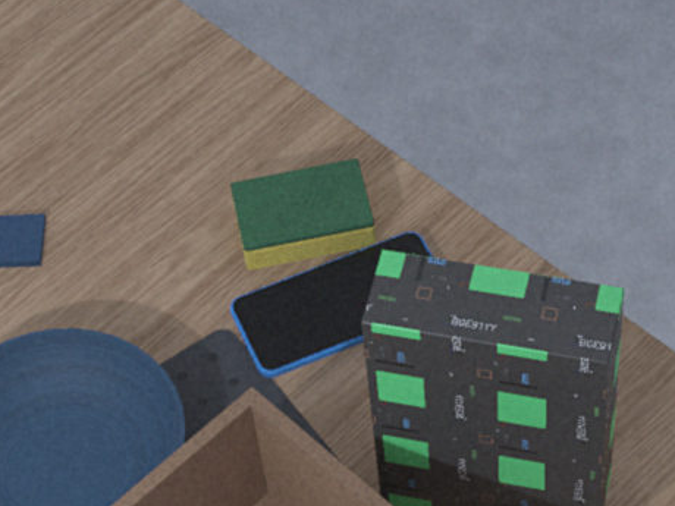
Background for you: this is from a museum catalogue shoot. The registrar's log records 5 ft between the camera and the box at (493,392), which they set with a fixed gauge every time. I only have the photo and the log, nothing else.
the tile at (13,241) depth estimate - 6 ft
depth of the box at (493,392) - 5 ft
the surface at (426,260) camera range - 5 ft
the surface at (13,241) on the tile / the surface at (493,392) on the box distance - 2 ft
